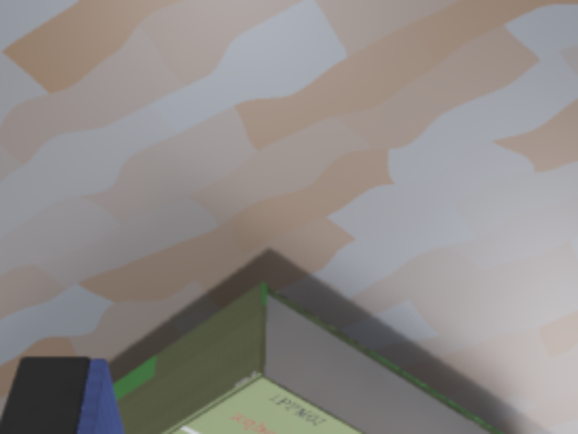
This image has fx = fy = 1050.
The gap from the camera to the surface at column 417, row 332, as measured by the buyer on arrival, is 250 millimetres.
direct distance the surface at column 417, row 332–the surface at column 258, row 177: 62 millimetres
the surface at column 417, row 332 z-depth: 250 millimetres
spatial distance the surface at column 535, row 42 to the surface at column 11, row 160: 104 millimetres
